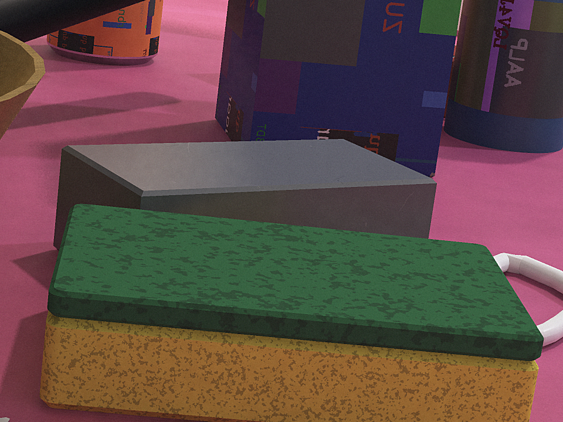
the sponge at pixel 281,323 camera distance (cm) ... 33.6
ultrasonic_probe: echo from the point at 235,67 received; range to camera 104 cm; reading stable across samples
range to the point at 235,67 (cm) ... 104
